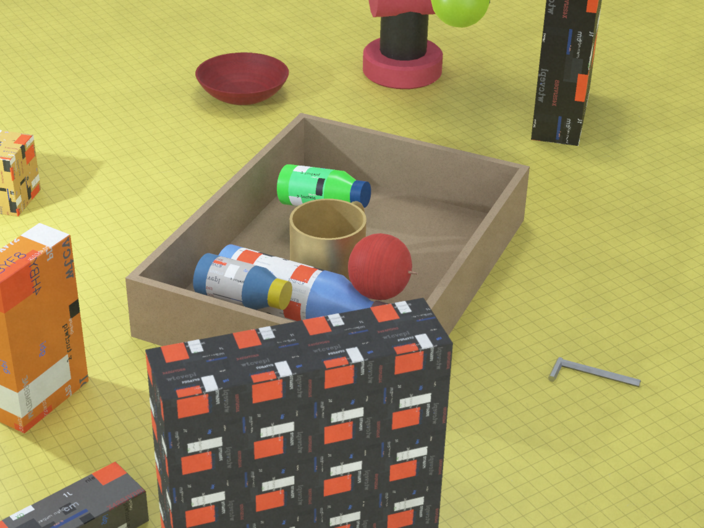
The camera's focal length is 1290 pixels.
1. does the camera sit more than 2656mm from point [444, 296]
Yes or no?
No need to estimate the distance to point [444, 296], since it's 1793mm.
no
